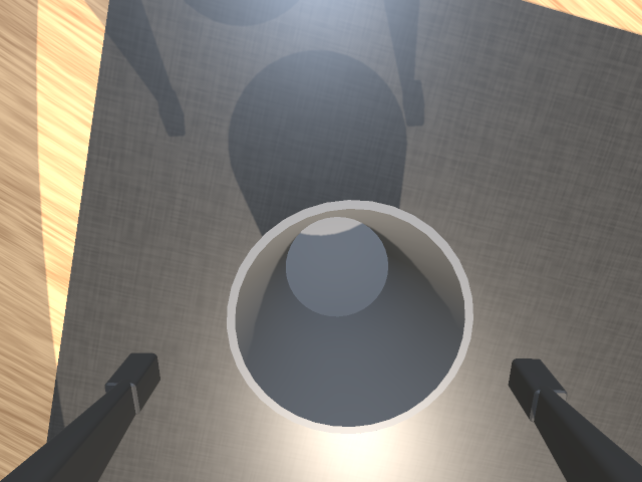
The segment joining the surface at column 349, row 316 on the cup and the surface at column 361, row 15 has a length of 15.6 centimetres.
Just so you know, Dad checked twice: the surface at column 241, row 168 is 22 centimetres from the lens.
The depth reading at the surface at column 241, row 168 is 22 centimetres.
